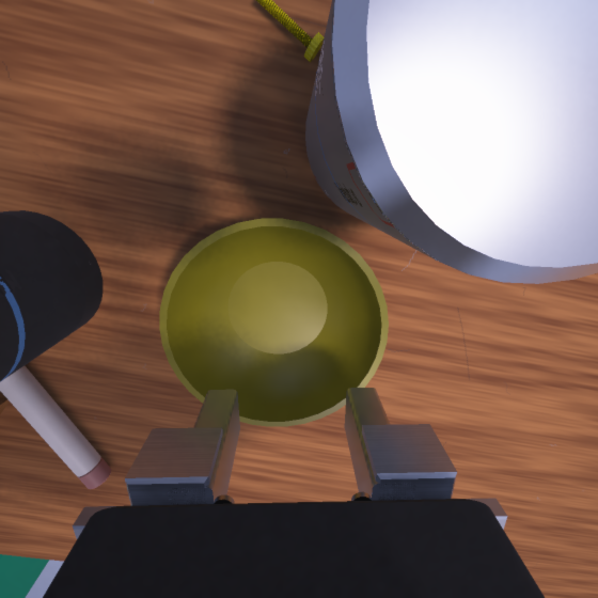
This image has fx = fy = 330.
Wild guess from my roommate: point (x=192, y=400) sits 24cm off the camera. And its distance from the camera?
19.1cm
